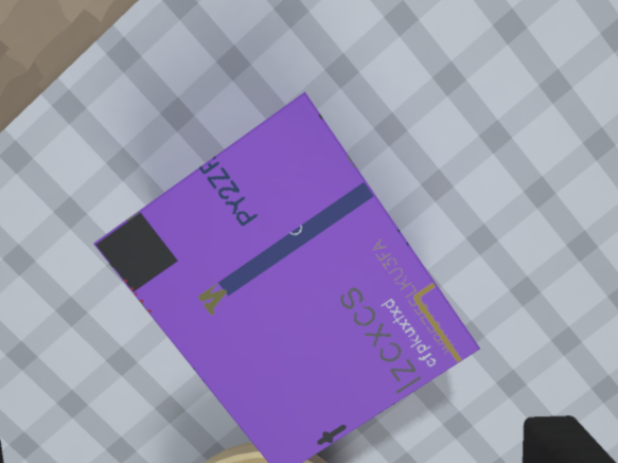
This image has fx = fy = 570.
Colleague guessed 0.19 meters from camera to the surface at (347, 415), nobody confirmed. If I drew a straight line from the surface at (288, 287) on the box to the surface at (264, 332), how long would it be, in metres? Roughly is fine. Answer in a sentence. In the real scene, the surface at (288, 287) on the box and the surface at (264, 332) are separated by 0.02 meters, point to point.
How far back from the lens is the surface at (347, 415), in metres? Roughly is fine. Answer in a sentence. The surface at (347, 415) sits 0.21 meters from the camera.
